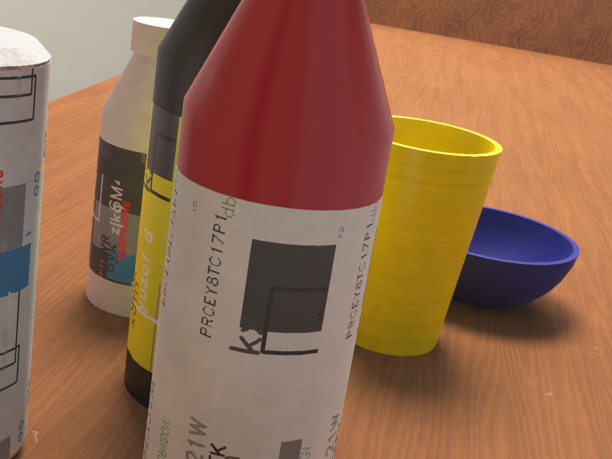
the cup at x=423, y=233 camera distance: 0.394 m
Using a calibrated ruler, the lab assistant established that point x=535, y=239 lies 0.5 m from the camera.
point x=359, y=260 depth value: 0.238 m
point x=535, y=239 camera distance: 0.5 m
